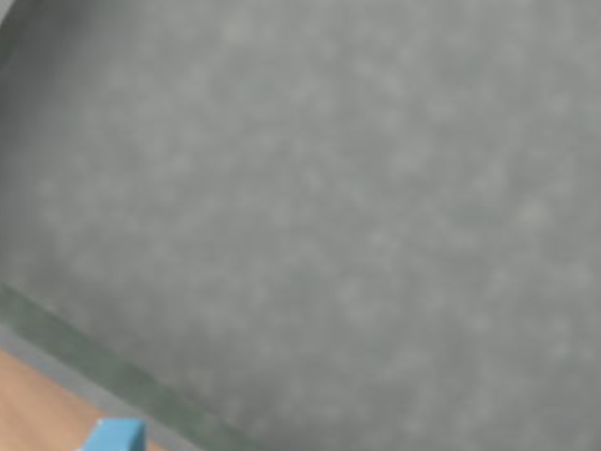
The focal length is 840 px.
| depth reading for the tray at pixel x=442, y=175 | 9 inches |
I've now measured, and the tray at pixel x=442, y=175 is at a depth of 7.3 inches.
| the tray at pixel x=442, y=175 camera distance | 7.3 inches |
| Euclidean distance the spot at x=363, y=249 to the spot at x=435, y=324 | 1 inch |
